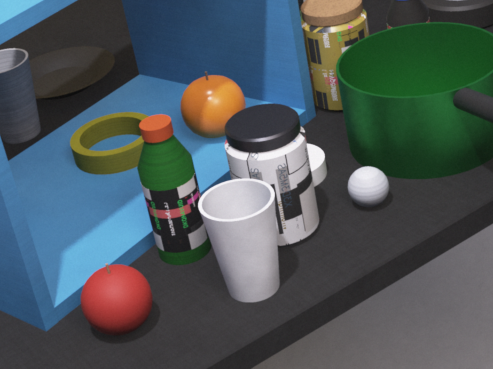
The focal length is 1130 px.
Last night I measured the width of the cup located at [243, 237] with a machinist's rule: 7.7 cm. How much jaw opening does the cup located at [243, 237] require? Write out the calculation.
Real size = 7.7 cm (your figure)
So the width is 7.7 cm.
